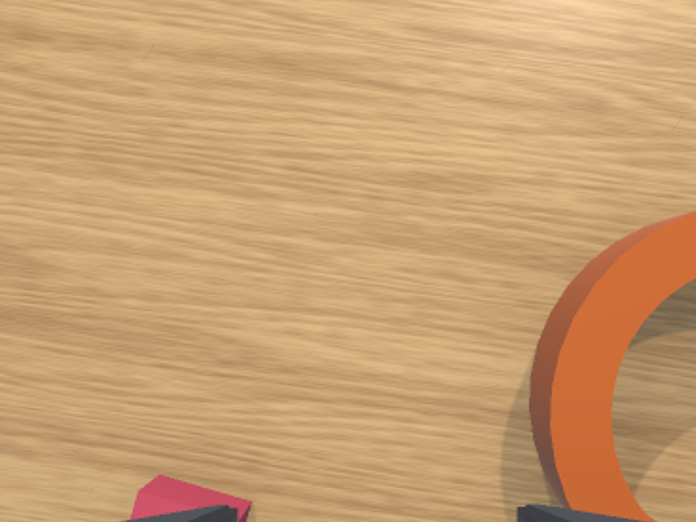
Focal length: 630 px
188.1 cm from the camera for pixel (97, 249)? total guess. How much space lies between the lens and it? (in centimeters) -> I'd estimate 18.4 cm.
